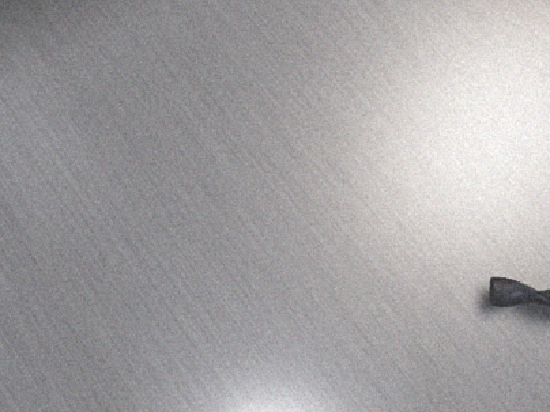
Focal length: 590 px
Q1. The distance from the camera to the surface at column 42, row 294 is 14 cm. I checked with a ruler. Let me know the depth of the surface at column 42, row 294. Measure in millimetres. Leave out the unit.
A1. 140

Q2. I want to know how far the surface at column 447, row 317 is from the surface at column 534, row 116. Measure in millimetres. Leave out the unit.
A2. 67

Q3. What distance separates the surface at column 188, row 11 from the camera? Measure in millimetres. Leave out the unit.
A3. 172

